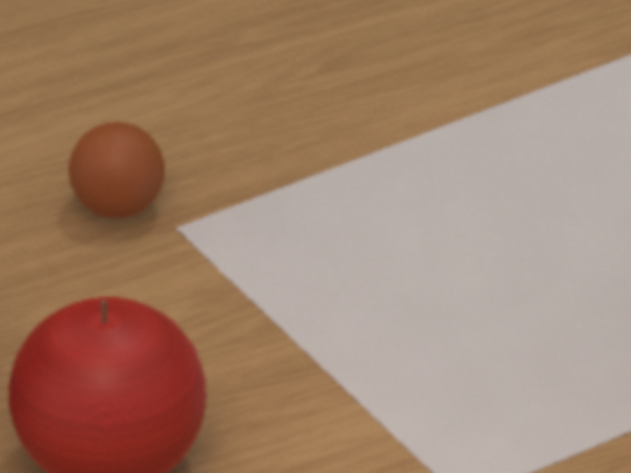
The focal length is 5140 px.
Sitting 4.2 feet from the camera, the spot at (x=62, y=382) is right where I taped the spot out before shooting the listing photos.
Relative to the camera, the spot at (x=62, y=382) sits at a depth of 4.2 feet.
